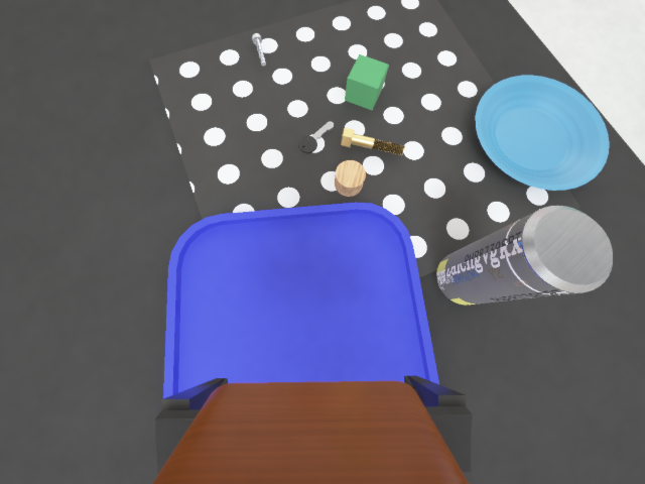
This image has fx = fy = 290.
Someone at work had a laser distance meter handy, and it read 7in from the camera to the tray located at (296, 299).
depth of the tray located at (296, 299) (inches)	7
